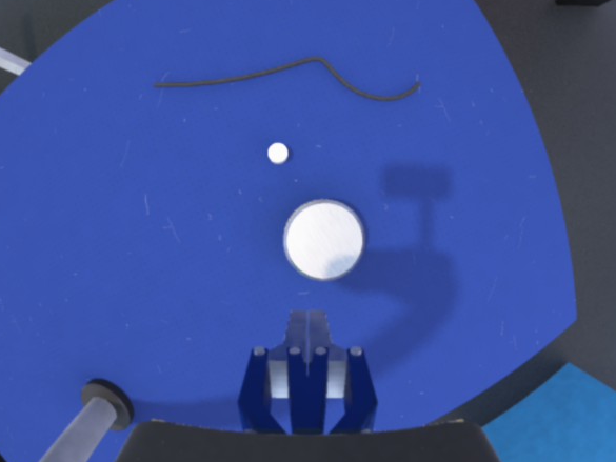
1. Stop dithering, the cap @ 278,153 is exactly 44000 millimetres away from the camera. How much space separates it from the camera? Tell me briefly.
It looks closer to 317 millimetres, so I'd double-check that 44000 millimetres.
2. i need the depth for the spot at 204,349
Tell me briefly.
About 352 millimetres.
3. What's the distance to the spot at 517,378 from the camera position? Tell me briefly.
Looks like 1239 millimetres.
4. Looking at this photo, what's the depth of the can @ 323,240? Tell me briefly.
Its depth is about 312 millimetres.
